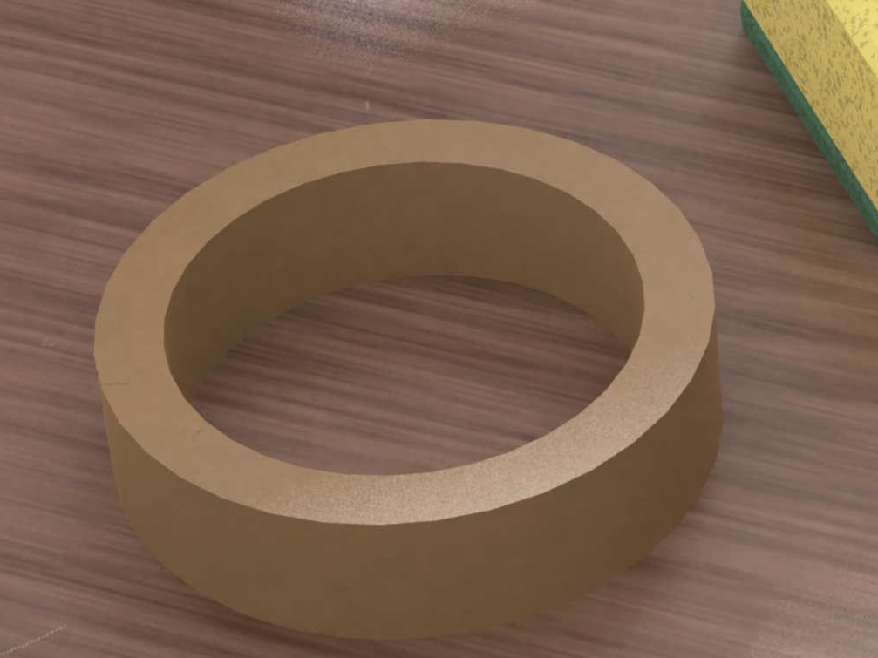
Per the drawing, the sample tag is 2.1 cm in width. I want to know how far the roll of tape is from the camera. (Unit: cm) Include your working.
Real size ≈ 9.6 cm
Opposite edges: (102, 403), (717, 356)
Apparent size = √((717 - 102)² + (403 - 356)²) = 617 px
Focal length ≈ 5790 px
Depth = focal length × real size / apparent size = 5790 × 9.6 / 617 = 90.1 cm
